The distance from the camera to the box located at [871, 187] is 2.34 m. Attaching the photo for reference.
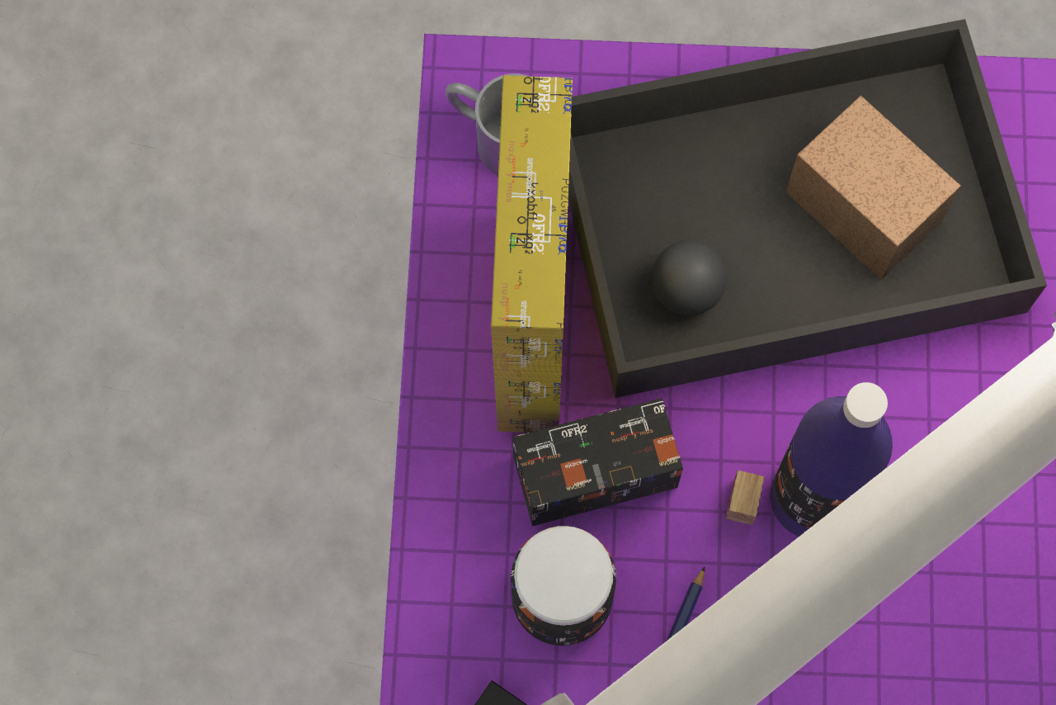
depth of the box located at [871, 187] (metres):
2.34
